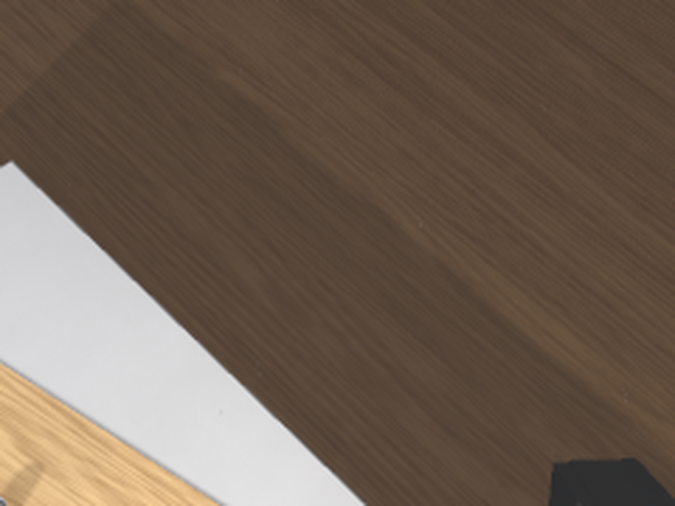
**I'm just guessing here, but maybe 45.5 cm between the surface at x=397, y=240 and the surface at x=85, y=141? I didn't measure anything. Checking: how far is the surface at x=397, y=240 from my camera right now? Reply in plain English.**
135.1 cm or so.

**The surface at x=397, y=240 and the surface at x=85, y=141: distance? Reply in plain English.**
About 44.9 cm apart.

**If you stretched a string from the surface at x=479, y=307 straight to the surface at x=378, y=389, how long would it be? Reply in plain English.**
My estimate is 20.3 cm.

